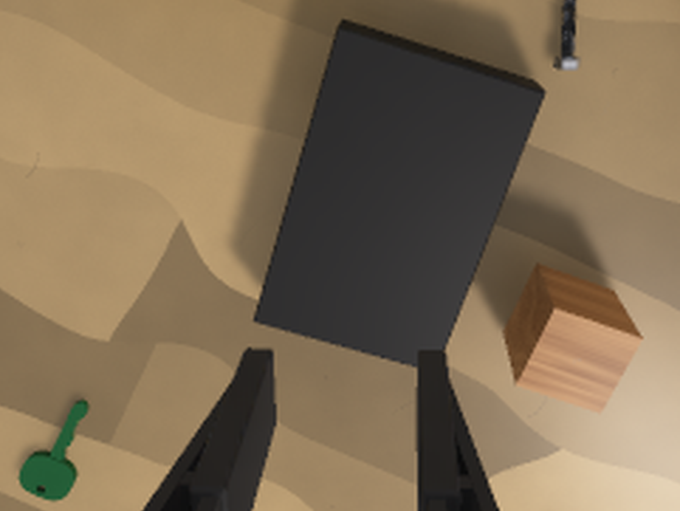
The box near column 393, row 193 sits 217 mm from the camera.
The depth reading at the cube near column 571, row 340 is 222 mm.
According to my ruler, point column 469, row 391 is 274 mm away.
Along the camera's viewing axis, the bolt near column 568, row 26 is 200 mm out.
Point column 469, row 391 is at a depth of 274 mm.
